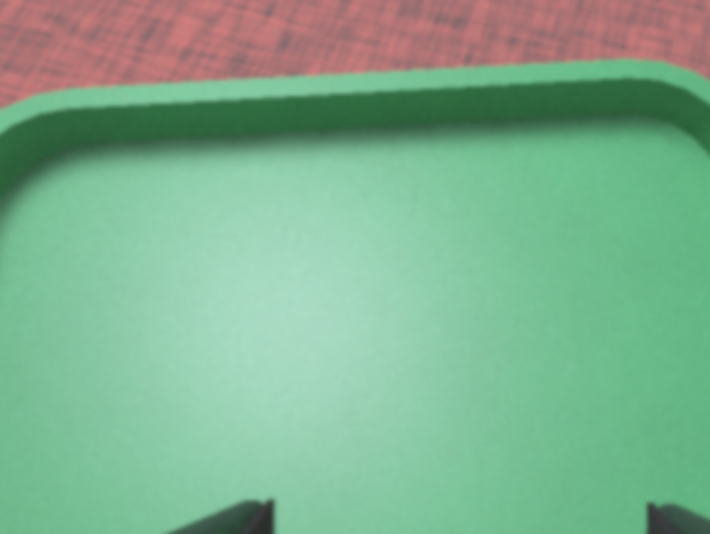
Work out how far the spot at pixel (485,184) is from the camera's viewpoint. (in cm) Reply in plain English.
Along the camera's viewing axis, the spot at pixel (485,184) is 21.6 cm out.

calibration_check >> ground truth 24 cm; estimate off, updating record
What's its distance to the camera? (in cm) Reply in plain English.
The spot at pixel (485,184) has a depth from the camera of 24 cm.

